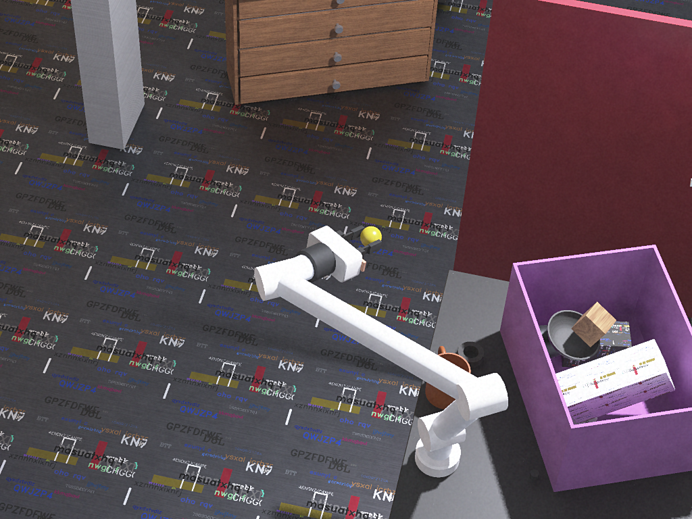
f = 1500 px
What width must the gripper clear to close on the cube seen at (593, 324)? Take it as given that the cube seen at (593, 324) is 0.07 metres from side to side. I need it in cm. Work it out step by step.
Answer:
Real size ≈ 7.0 cm (given)
No estimate is needed, so the answer is 7.0 cm.
